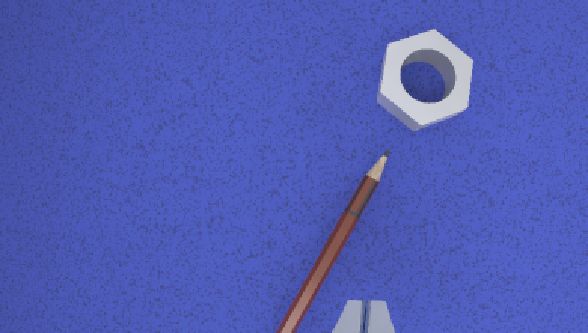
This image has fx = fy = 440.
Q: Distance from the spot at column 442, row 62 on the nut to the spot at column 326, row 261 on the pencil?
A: Just about 0.104 metres.
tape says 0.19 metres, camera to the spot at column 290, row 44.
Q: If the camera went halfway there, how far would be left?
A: It works out to 0.095 metres.
